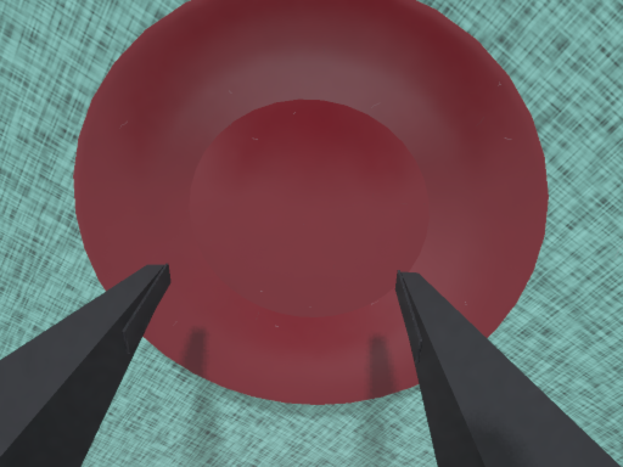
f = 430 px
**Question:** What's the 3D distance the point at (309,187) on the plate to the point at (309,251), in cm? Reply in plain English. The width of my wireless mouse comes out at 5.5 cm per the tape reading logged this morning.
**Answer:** approx 3 cm

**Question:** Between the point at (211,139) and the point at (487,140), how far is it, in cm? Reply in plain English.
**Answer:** roughly 10.2 cm

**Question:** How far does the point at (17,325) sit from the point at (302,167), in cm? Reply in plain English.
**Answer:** My estimate is 17.4 cm.

